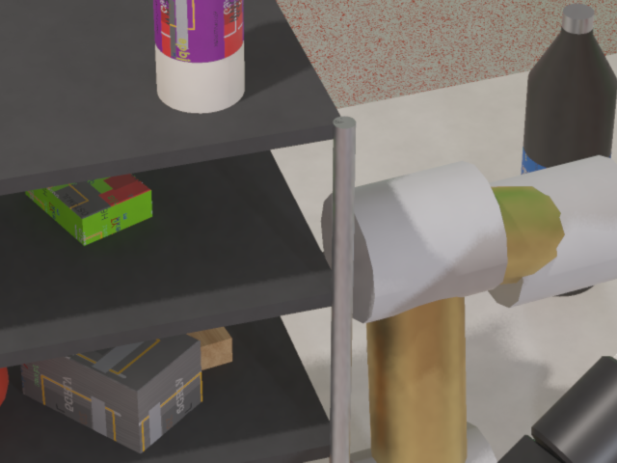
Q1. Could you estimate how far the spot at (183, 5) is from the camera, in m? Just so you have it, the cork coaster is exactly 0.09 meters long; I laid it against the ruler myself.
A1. 1.5 meters

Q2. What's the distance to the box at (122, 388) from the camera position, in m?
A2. 1.7 meters

